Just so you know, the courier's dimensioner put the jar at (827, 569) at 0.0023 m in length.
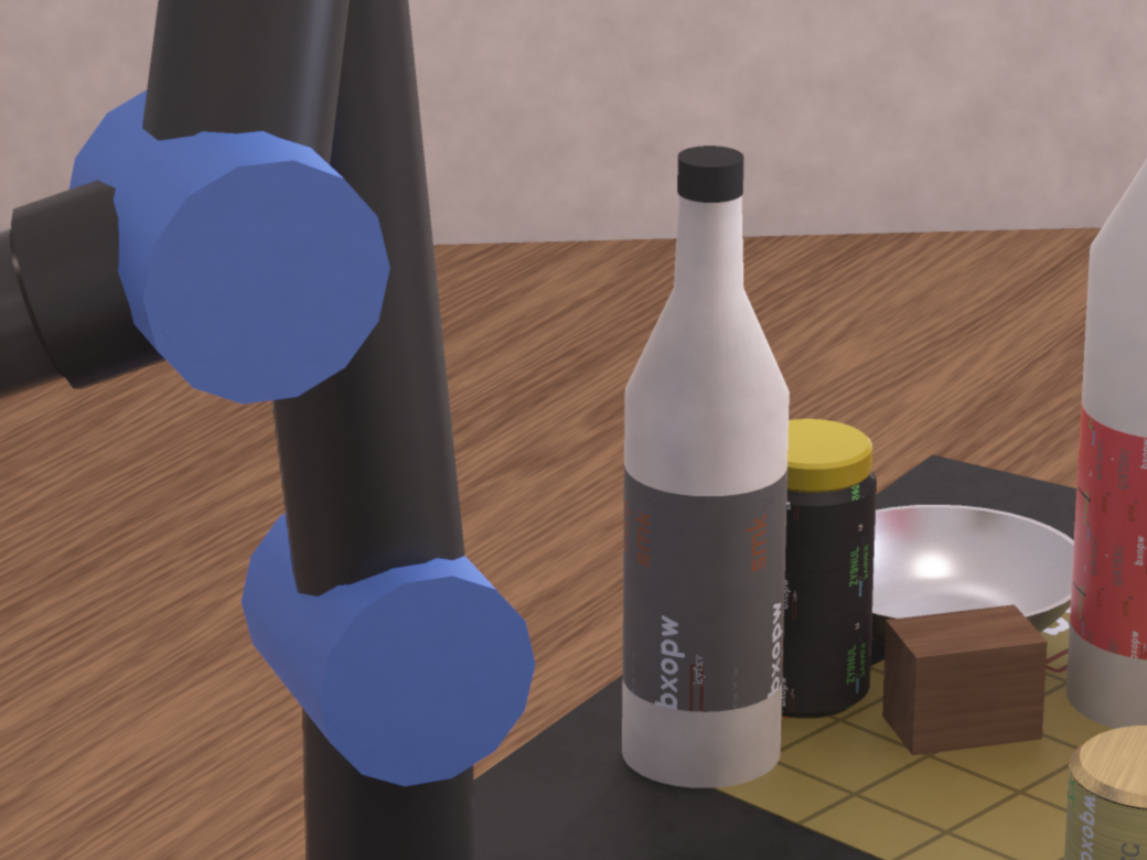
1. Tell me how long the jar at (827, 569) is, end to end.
I think there's been a mix-up: it looks like 0.14 m, not 0.0023 m.
